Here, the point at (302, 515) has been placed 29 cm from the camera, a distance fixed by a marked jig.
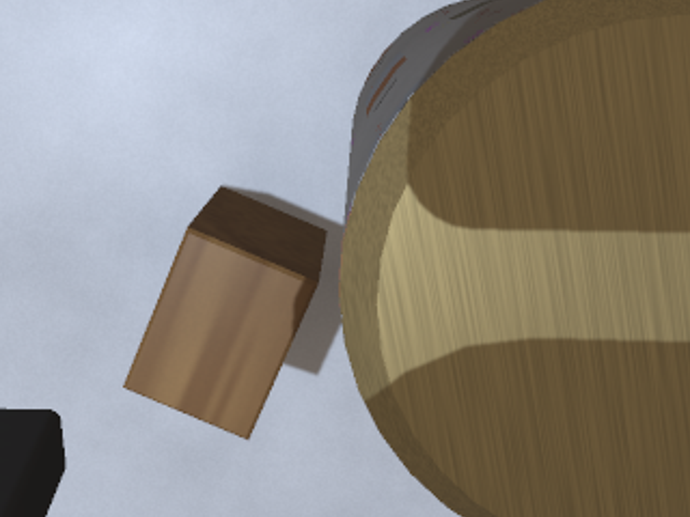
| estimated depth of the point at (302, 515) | 29 cm |
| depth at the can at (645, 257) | 11 cm |
